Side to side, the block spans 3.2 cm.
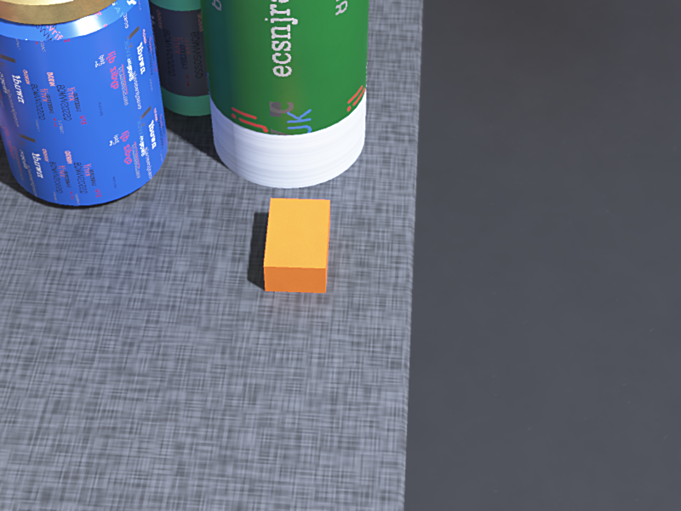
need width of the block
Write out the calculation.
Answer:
True size: about 3.2 cm (as stated)
Answer: 3.2 cm
